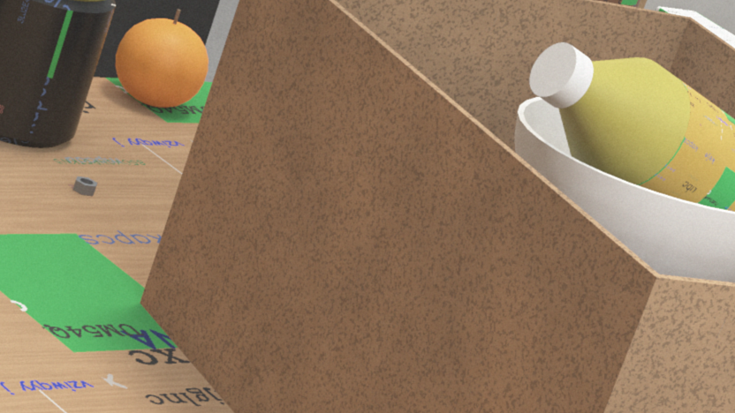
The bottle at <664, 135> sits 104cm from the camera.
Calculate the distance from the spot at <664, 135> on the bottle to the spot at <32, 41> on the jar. roughly 35cm
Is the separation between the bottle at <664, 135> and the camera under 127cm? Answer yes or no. yes
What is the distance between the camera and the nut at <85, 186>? roughly 126cm
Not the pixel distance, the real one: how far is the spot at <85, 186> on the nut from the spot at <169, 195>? roughly 5cm
